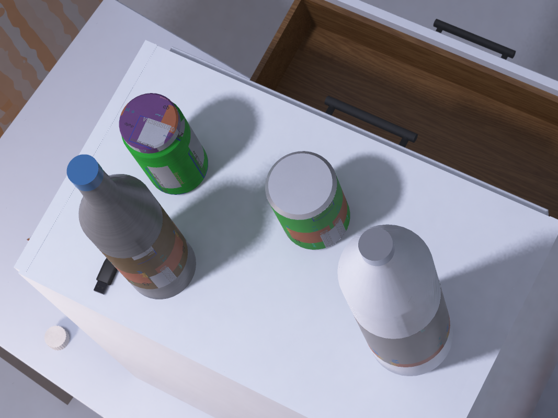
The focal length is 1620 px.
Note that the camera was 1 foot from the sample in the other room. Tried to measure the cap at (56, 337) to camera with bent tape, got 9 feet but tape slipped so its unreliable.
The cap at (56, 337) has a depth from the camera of 7.5 feet.
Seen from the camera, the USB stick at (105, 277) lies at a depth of 5.8 feet.
